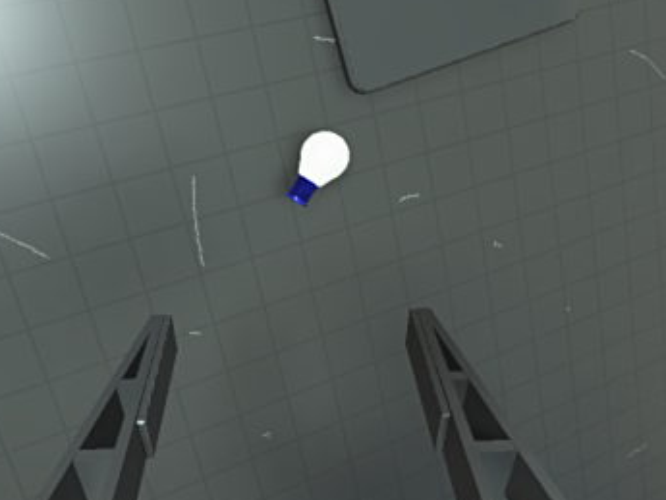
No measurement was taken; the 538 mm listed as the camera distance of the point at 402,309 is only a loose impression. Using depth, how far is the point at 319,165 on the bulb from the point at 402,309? approx 106 mm
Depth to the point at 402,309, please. About 313 mm from the camera.
